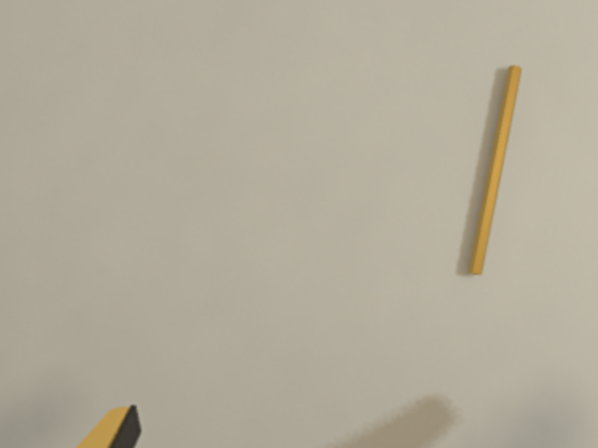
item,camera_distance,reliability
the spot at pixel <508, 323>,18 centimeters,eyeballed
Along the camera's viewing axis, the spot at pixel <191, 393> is 15.8 centimeters out.
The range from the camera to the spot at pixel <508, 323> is 15.2 centimeters.
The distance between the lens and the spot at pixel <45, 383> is 16.1 centimeters.
